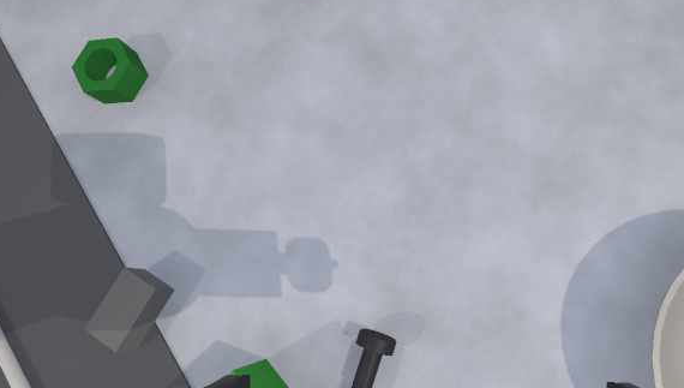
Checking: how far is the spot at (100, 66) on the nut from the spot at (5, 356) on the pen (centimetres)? My estimate is 20.6cm.
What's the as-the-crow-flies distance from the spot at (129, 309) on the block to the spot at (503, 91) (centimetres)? I get 27.1cm.
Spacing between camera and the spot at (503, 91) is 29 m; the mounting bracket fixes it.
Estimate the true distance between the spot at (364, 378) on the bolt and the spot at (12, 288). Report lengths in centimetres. My estimate is 25.5cm.
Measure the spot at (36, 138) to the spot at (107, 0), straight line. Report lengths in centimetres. 11.7cm
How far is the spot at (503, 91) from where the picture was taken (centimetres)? 29 m can't be right. It looks like about 29cm.
